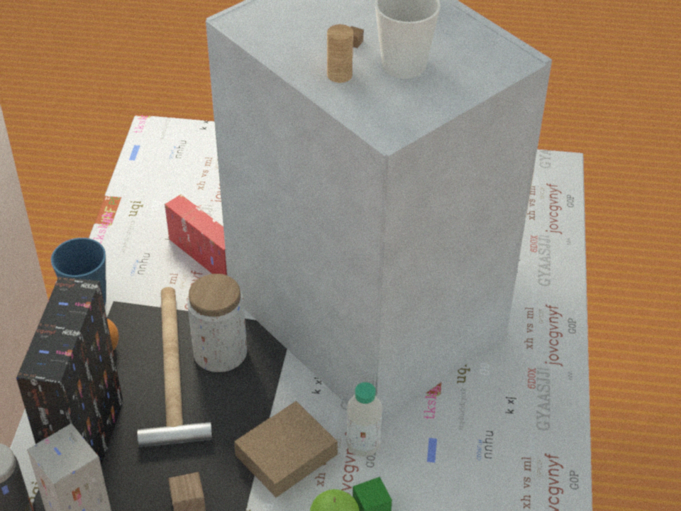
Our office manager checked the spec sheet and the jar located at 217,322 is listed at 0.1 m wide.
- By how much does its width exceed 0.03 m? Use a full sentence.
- That would be 0.07 m.
